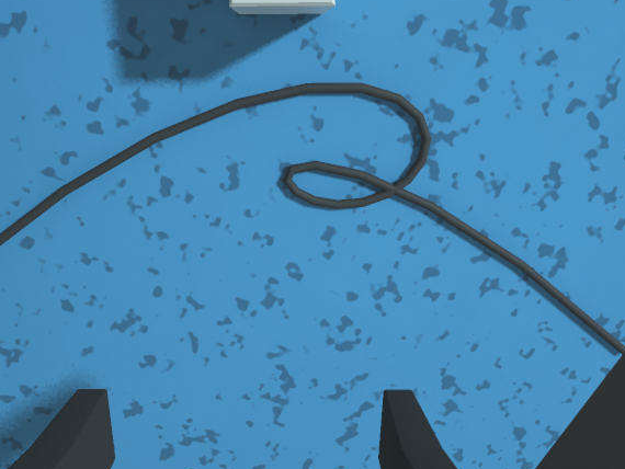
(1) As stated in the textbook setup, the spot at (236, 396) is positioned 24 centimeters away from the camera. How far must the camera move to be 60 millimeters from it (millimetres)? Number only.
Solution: 180
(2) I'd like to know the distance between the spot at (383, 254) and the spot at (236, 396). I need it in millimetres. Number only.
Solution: 94
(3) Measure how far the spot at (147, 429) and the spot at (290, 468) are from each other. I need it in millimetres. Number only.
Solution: 71
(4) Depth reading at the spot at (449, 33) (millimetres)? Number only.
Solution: 193
